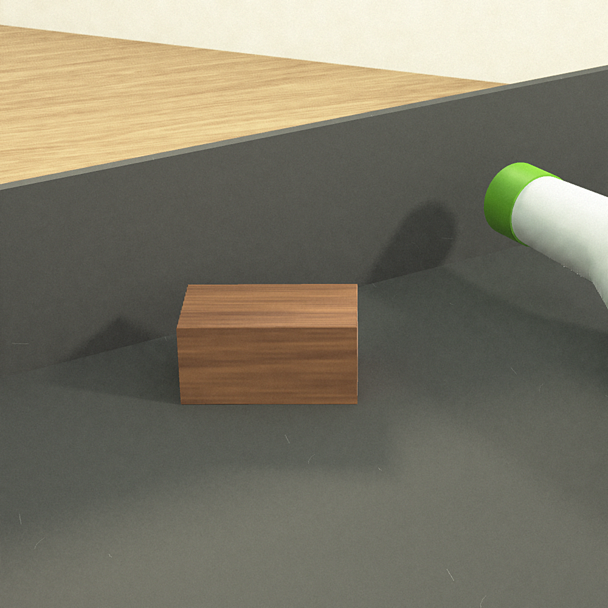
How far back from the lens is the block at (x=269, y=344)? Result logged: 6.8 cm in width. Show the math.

True size ~ 6.8 cm, as given
Edge pixels: (177, 344), (357, 344)
Apparent size = 357 - 177 = 180 px
Focal length ~ 1550 px
Depth = focal length * true size / apparent size = 1550 * 6.8 / 180 = 58.6 cm
